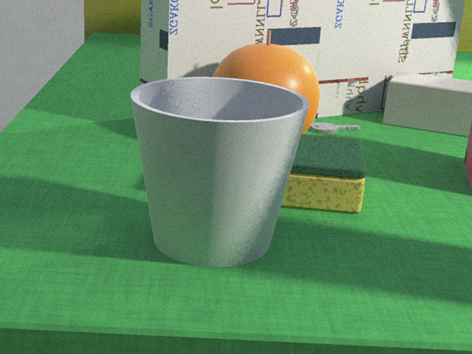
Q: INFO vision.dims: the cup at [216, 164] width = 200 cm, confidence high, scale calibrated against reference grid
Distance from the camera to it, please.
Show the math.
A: 200 cm can't be right, so I'll go by the picture.
True size ≈ 7.2 cm
Endpoints: (143, 171), (290, 171)
Size in pixels = 290 − 143 = 147 px
Focal length ≈ 740 px
Depth = focal length × true size / size in pixels = 740 × 7.2 / 147 = 36.2 cm
